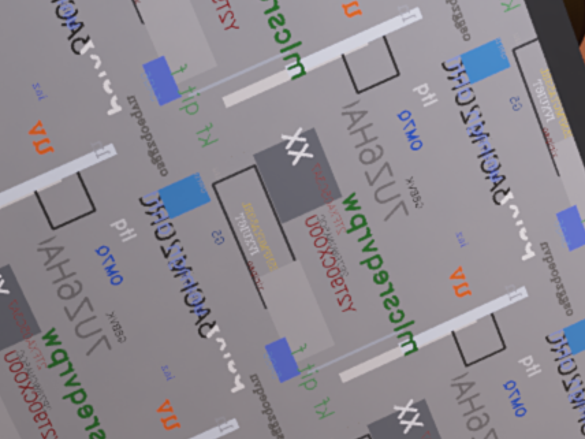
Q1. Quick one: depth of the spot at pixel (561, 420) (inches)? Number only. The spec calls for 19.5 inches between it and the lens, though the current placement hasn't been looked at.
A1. 22.9

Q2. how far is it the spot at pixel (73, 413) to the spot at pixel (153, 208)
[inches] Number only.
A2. 2.2

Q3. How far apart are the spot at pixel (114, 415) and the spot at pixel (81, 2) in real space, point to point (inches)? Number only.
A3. 4.1

